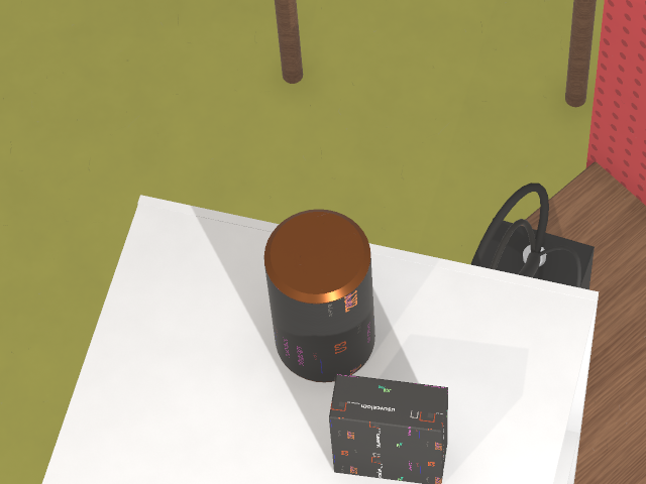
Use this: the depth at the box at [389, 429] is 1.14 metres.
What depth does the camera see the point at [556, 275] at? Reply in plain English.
1.69 metres.

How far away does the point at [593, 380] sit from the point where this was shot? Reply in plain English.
The camera is 1.78 metres from the point at [593, 380].

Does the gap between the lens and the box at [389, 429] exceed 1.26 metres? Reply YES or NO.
NO.

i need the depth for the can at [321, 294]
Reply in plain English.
That's 1.14 metres.

